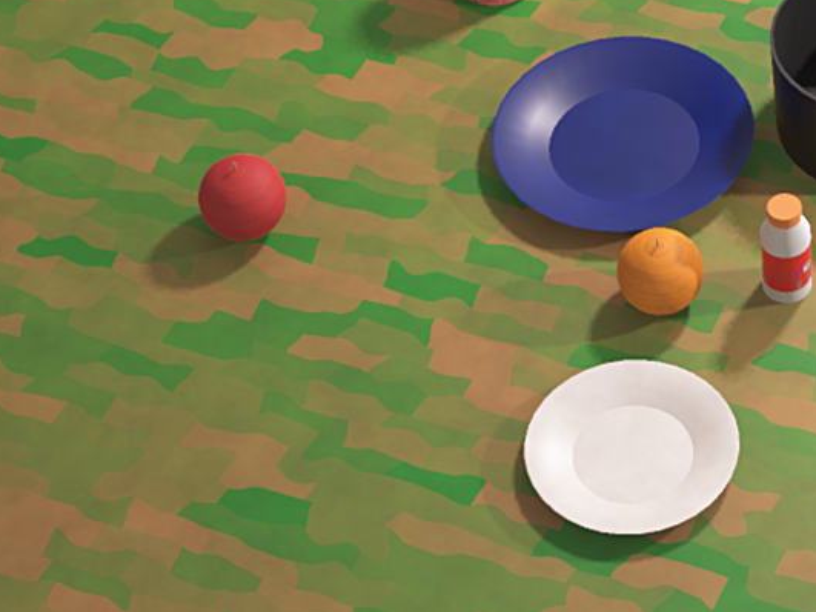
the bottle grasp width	0.04 metres.
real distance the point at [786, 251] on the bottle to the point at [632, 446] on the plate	0.22 metres.
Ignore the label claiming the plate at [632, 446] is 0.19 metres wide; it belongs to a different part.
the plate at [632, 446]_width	0.18 metres.
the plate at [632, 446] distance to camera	2.6 metres.
